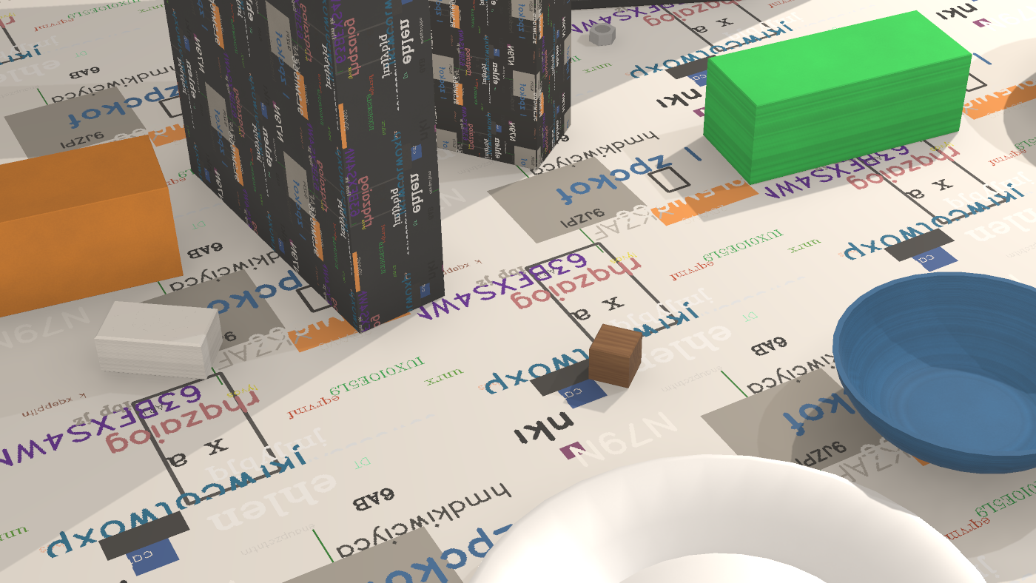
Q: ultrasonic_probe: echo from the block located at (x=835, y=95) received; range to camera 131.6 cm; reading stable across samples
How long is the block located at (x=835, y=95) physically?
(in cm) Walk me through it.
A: Depth ≈ 131.6 cm, as given
Edges: (703, 127), (969, 66)
Apparent size = √((969 − 703)² + (127 − 66)²) = 273 px
Focal length ≈ 1680 px
Actual size = depth × apparent size ÷ focal length = 131.6 × 273 ÷ 1680 = 21.4 cm
